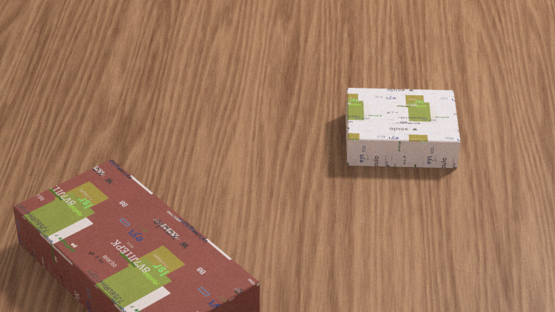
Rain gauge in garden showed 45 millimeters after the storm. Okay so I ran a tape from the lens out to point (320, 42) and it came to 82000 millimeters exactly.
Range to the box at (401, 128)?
about 1014 millimeters
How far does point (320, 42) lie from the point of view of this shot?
That 82000 millimeters doesn't fit this picture. I'd estimate 1163 millimeters.
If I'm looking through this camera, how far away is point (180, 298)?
about 847 millimeters
